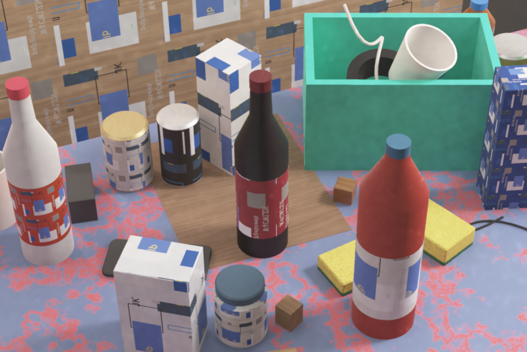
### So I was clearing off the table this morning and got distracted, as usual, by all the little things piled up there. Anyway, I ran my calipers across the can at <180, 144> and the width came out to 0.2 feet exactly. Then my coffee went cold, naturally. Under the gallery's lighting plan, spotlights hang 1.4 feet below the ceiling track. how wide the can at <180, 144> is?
0.2 feet.

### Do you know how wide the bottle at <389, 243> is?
Approx. 0.3 feet.

